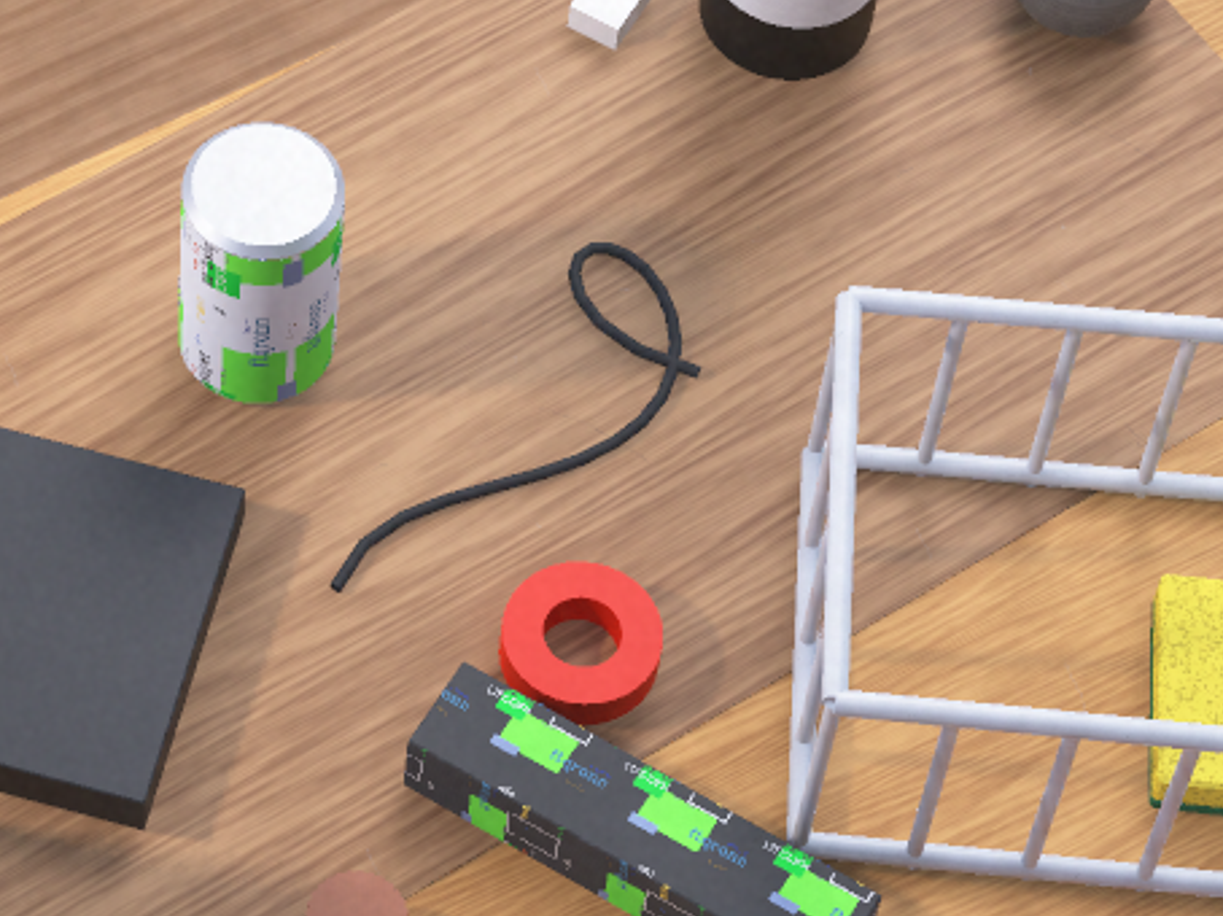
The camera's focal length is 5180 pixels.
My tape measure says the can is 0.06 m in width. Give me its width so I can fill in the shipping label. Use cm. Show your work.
Actual span = 6.0 cm (from the question)
Answer: 6.0 cm
